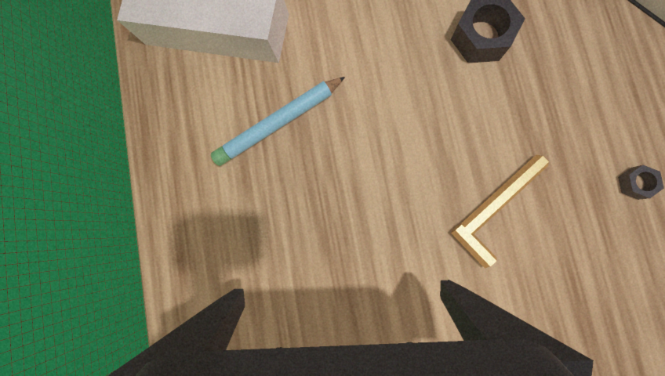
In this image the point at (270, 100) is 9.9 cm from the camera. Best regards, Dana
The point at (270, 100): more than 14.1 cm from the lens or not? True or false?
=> false
